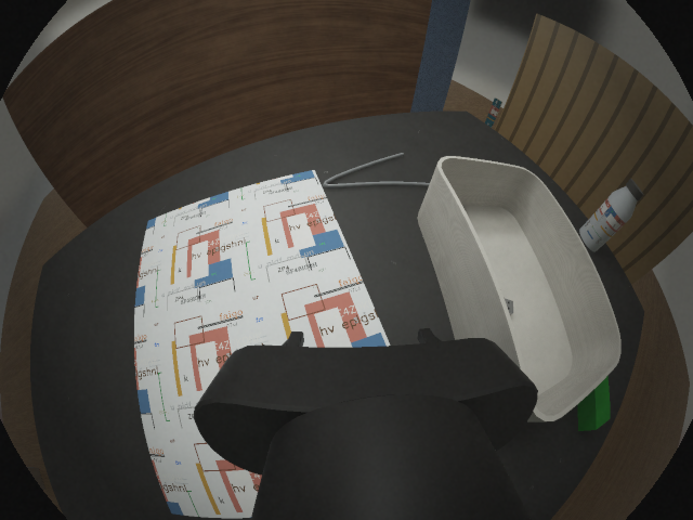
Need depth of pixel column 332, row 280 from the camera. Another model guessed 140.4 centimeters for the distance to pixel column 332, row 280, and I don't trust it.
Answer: 18.3 centimeters
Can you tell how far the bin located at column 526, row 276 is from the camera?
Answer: 18.9 centimeters
